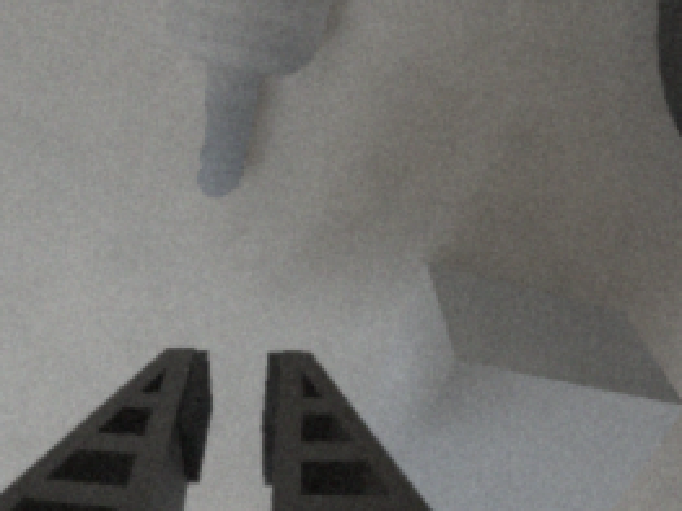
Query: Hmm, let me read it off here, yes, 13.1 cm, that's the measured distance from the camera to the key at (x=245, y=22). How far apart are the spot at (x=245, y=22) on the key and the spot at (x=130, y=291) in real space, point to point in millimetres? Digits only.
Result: 77
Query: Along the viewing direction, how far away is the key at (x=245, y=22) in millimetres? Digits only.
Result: 131
